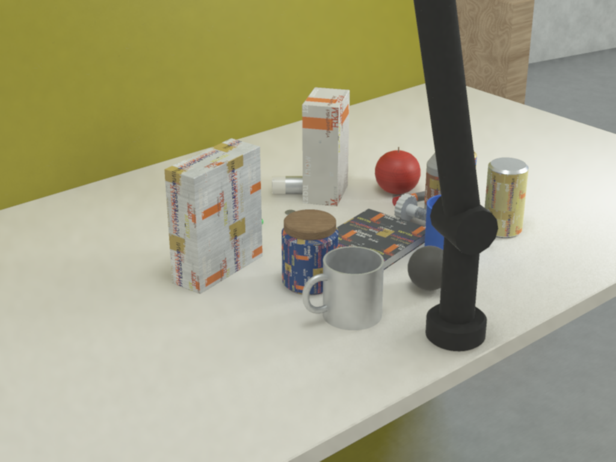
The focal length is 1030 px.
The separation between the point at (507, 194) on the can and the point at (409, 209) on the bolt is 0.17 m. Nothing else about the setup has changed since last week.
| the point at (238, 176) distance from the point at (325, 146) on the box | 0.27 m |
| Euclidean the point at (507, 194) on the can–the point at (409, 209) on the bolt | 0.17 m |
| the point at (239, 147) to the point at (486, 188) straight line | 0.42 m |
